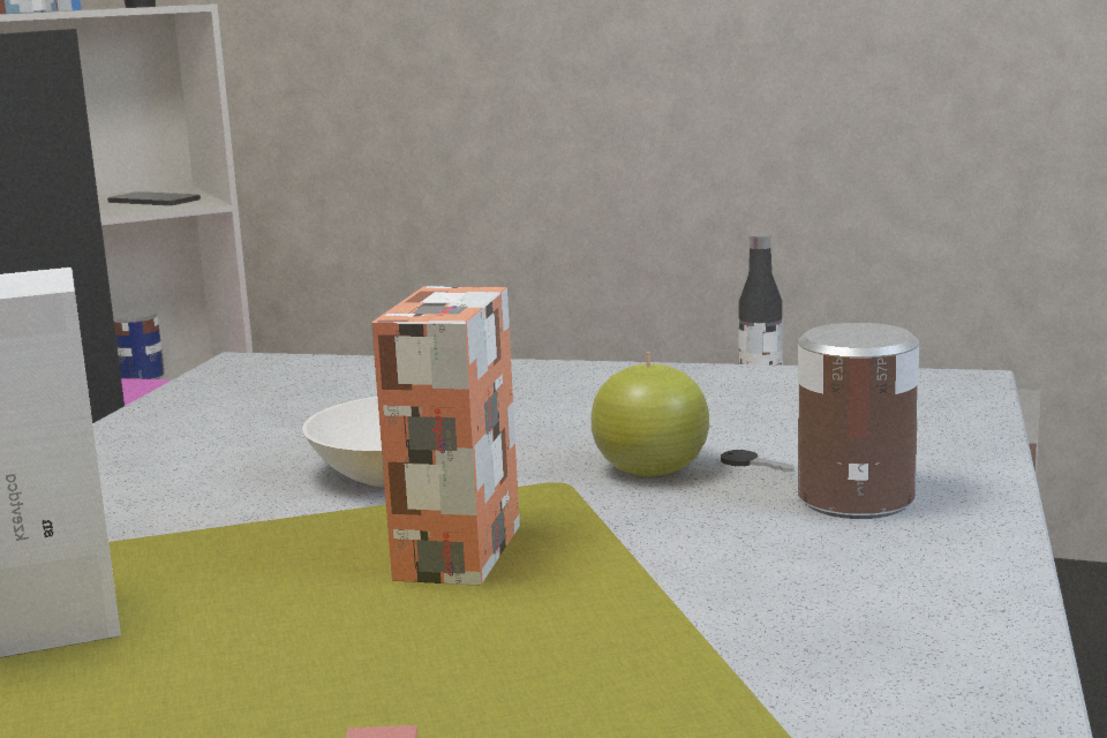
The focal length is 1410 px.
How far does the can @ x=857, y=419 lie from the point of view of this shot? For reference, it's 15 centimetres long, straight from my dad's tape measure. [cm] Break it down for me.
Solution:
Actual span = 15.0 cm (as stated)
Edge pixels: (858, 323), (858, 518)
Span in the image = 518 − 323 = 195 px
Depth = focal length × actual span ÷ span in the image = 1410 × 15.0 ÷ 195 = 108.5 cm
